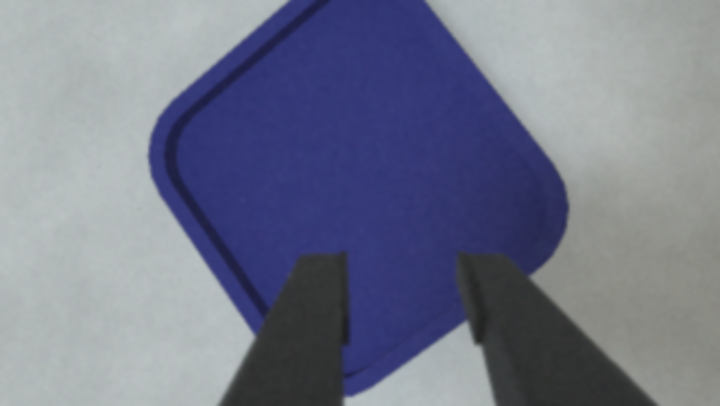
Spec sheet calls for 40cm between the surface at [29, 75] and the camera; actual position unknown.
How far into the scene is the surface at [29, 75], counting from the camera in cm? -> 34cm.
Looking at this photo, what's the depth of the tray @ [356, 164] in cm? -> 31cm.
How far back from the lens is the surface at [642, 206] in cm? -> 29cm.
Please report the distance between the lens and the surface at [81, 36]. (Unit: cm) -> 34cm.
